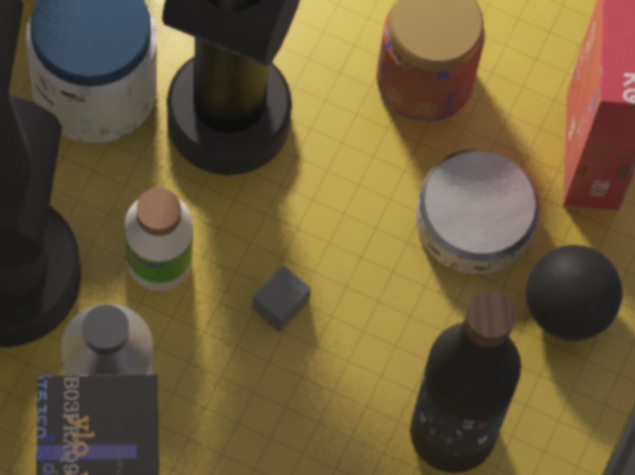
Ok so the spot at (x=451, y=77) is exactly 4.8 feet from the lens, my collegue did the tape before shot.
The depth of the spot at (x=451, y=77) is 4.8 feet.
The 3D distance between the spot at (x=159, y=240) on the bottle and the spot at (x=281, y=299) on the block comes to 0.3 feet.
